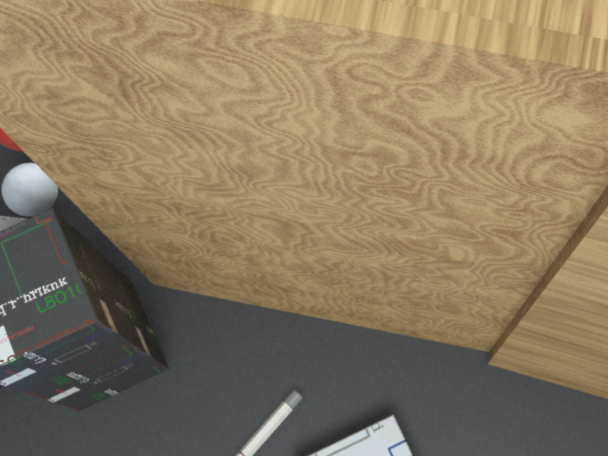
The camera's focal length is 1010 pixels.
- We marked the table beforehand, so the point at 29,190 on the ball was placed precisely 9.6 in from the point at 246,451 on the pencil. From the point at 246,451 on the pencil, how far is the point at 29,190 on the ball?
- 9.6 in
